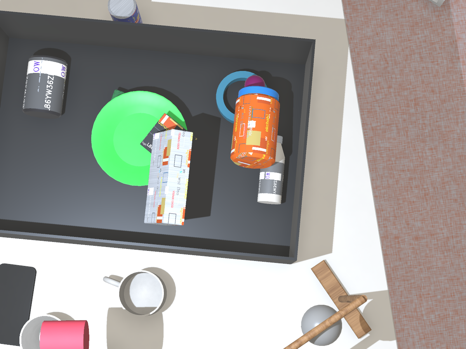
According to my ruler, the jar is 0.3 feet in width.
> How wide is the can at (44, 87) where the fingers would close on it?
0.3 feet
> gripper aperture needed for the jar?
0.3 feet
